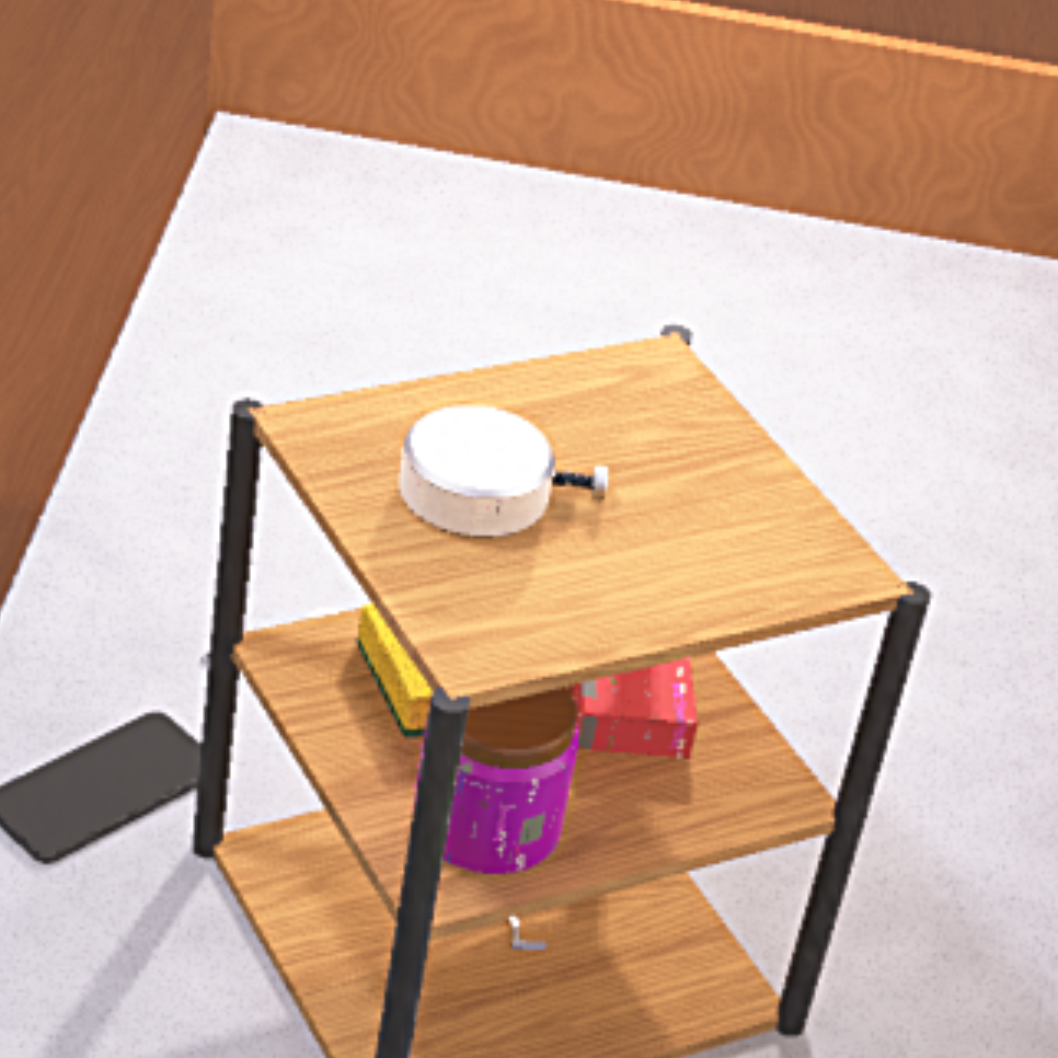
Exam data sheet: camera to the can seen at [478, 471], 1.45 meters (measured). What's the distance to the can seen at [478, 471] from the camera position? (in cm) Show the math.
Depth = 145.0 cm (given)
Answer: 145.0 cm
